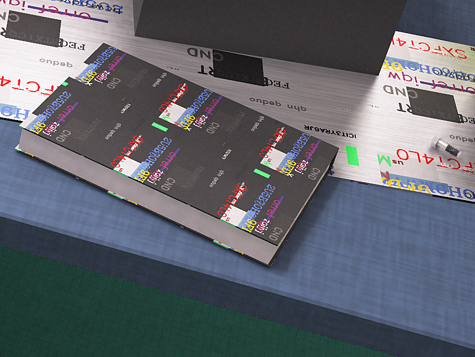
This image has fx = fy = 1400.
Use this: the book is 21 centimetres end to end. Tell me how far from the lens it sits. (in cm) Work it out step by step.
Actual size ≈ 21.0 cm (from the question)
Endpoints: (54, 91), (306, 209)
Apparent size = √((306 - 54)² + (209 - 91)²) = 278 px
Depth = focal length · actual size / apparent size = 1400 · 21.0 / 278 = 105.8 cm
